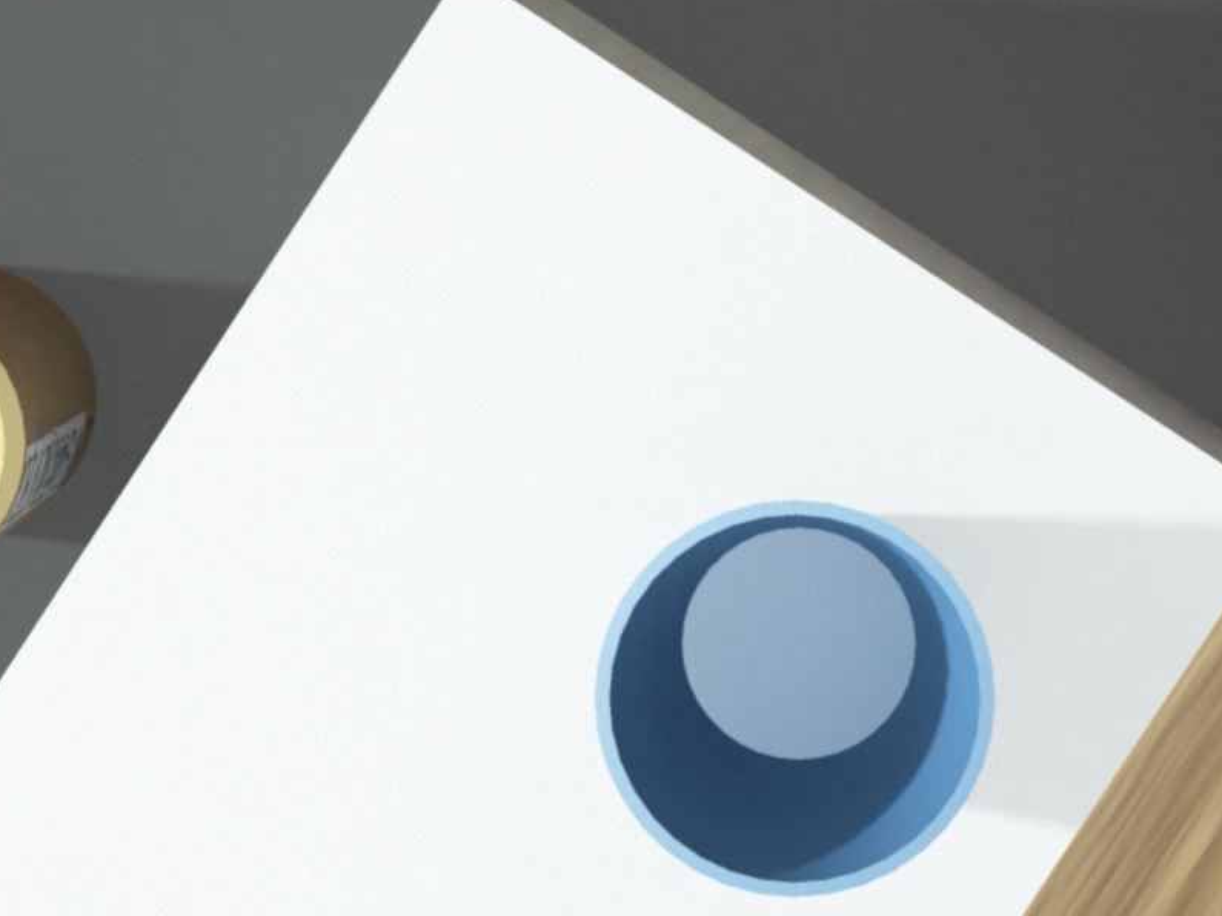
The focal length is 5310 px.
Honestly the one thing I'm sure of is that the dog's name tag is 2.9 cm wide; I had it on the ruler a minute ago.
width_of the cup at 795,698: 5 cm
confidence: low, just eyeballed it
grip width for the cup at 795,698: 8 cm
